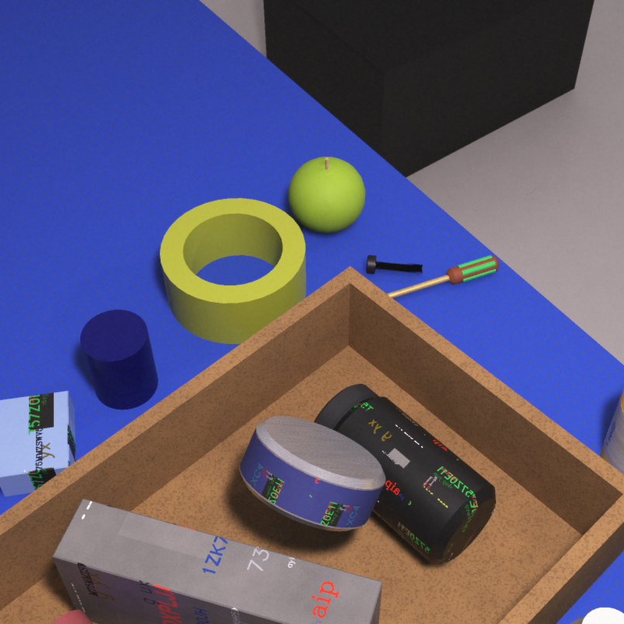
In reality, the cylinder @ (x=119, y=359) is 1.8 inches wide.
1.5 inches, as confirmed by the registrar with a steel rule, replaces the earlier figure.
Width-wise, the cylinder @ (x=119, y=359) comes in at 1.5 inches.
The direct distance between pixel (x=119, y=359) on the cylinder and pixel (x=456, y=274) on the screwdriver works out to 9.2 inches.
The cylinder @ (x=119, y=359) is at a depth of 23.5 inches.
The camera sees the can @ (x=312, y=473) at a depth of 19.4 inches.
